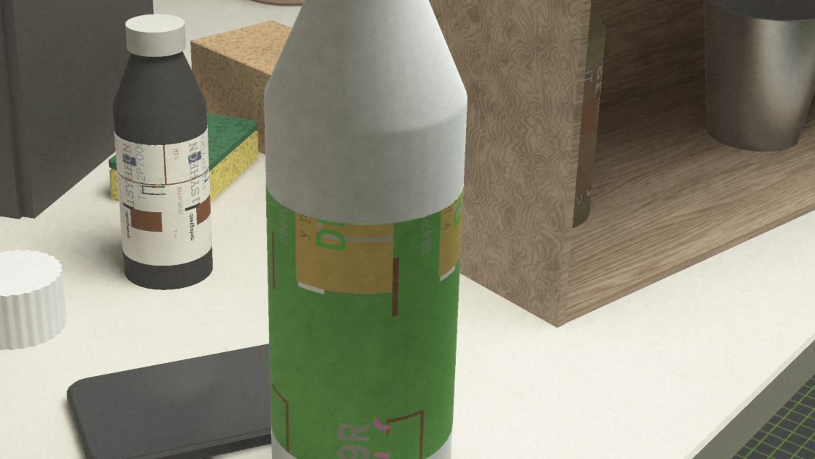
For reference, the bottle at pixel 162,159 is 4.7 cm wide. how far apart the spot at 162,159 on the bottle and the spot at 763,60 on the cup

40.5 cm.

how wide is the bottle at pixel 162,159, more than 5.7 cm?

No.

